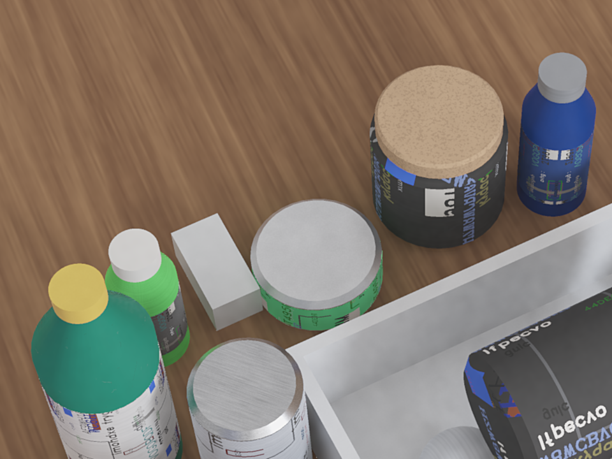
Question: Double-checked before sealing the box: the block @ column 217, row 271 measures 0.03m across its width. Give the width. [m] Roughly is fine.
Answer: 0.03m

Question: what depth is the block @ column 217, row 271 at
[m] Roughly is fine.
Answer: 0.97m

